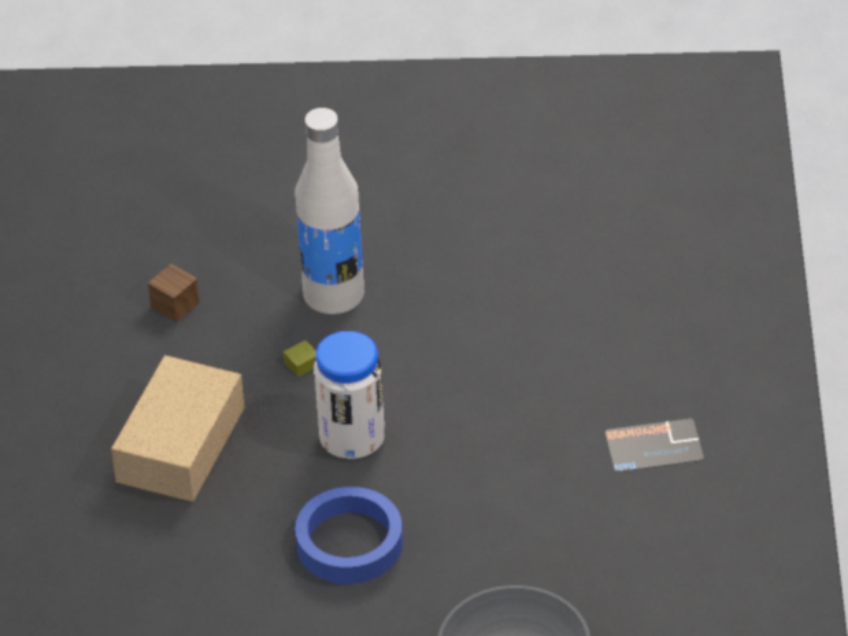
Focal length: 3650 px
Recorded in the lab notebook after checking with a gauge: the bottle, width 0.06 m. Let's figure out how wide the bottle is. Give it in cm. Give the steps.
True size = 6.0 cm, as given
There's nothing to calculate: the width is 6.0 cm.
